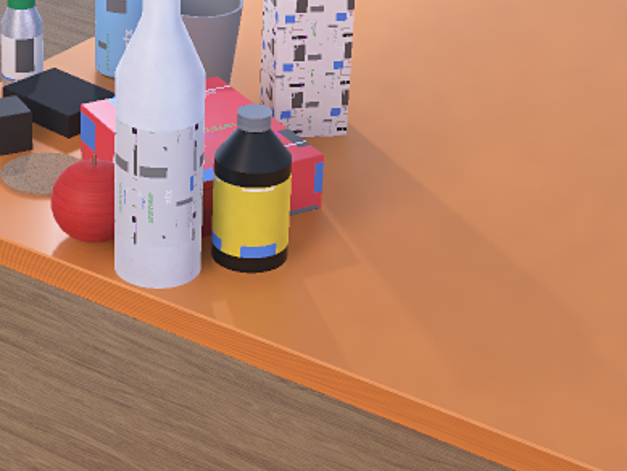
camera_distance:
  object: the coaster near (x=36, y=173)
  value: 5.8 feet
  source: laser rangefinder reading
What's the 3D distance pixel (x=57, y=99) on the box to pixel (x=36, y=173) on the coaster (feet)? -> ~0.4 feet
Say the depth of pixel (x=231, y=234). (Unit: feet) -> ~5.3 feet
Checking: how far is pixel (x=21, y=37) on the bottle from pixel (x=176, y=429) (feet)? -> ~3.3 feet
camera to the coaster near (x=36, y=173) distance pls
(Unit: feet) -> 5.8 feet
